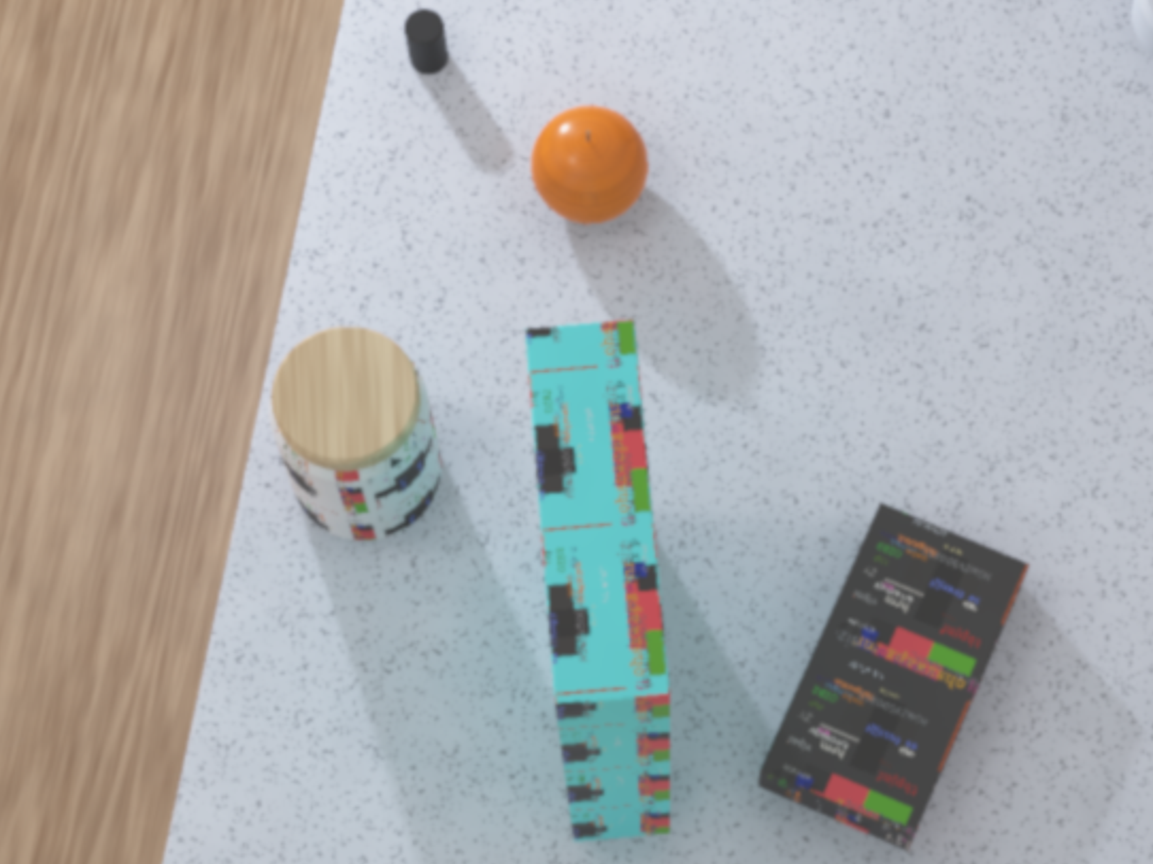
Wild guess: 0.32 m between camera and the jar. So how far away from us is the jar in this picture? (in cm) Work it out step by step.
Actual size ~ 8.2 cm
Opposite edges: (283, 457), (428, 408)
Size in the image = sqrt((428 - 283)**2 + (457 - 408)**2) = 153 px
Focal length ~ 2940 px
Depth = focal length * actual size / size in the image = 2940 * 8.2 / 153 = 157.6 cm
